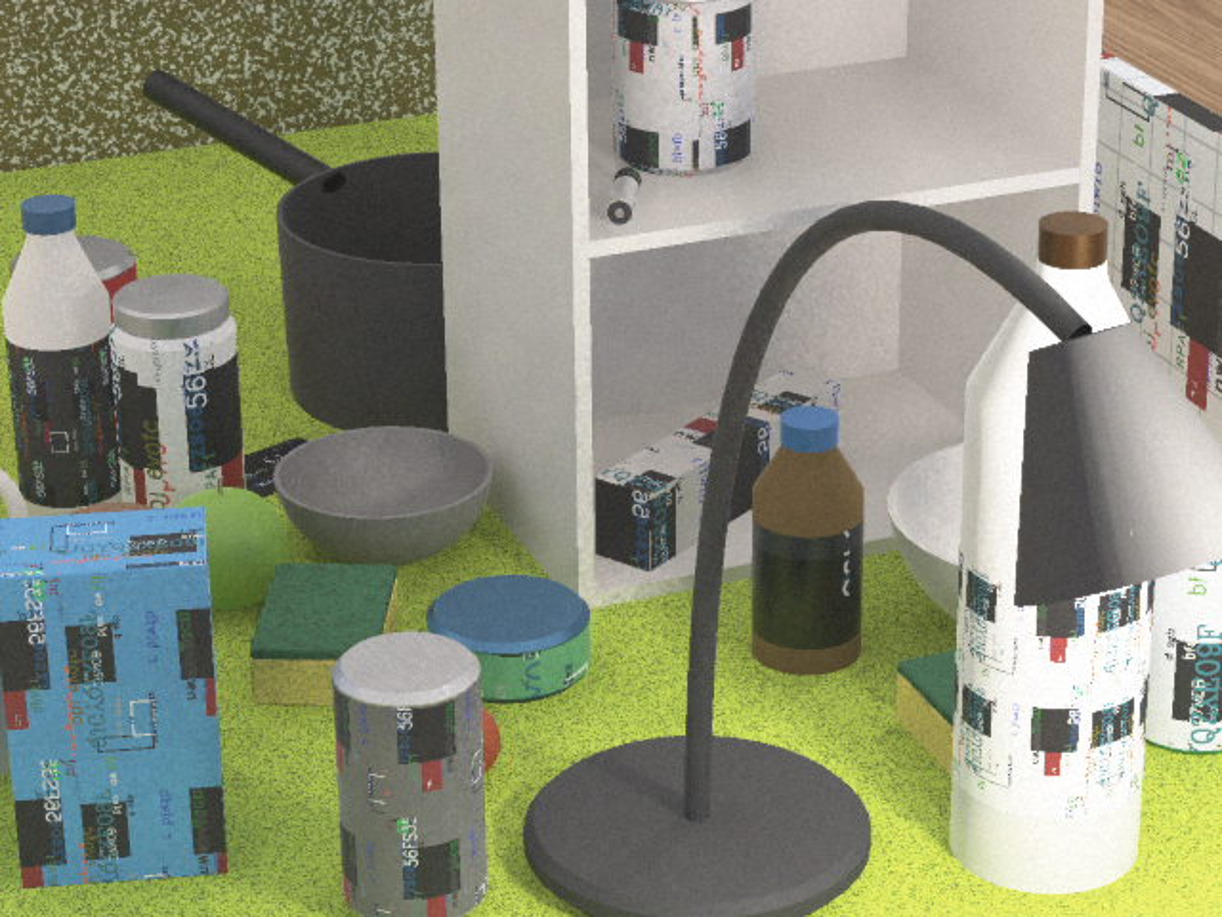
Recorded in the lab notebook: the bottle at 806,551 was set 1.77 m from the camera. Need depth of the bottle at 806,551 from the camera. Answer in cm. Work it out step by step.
Depth = 177.0 cm (from the question)
No estimate is needed, so the answer is 177.0 cm.
